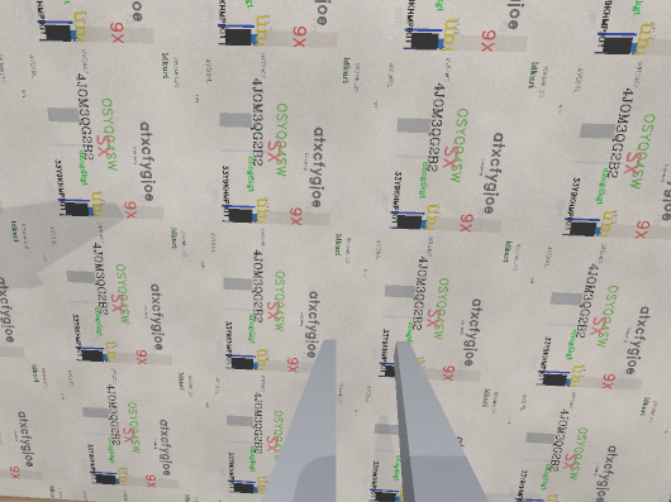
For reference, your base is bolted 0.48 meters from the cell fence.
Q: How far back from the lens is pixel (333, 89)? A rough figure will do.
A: ~0.19 meters
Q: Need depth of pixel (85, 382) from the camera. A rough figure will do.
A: ~0.23 meters
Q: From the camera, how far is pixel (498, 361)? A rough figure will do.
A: ~0.22 meters
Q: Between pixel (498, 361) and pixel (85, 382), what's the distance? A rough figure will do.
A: ~0.16 meters
